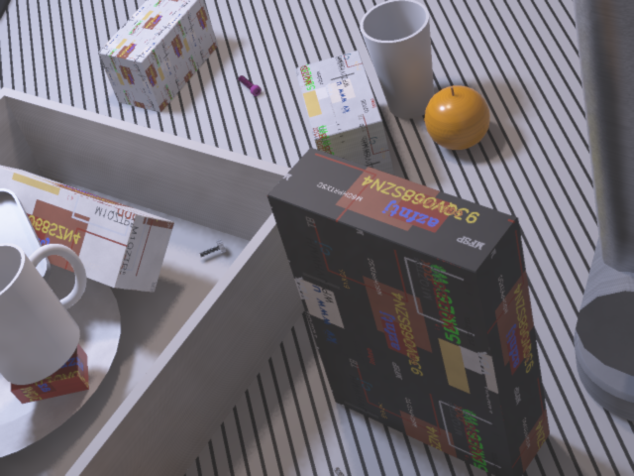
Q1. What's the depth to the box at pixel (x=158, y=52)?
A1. 1504mm.

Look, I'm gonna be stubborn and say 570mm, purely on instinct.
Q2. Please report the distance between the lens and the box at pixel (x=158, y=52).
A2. 1504mm.

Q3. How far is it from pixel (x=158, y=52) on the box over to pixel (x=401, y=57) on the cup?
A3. 299mm.

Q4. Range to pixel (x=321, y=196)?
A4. 998mm.

